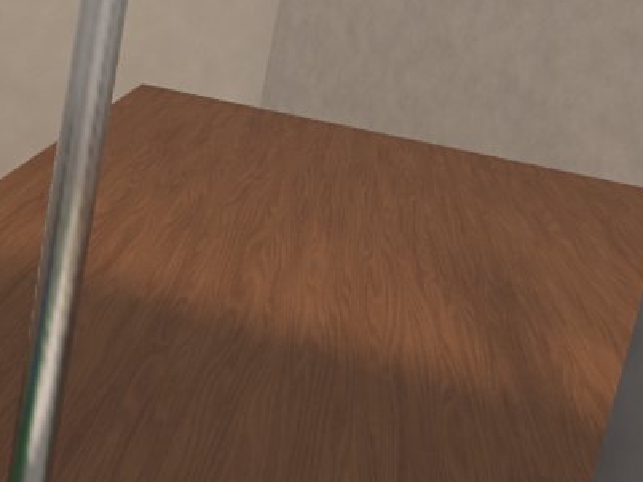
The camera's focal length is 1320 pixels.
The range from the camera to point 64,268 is 0.461 metres.
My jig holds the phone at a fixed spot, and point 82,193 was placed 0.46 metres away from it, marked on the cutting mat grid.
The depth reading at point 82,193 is 0.46 metres.
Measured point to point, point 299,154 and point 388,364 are 0.674 metres apart.
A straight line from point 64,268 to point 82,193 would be 0.028 metres long.
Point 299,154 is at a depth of 1.436 metres.
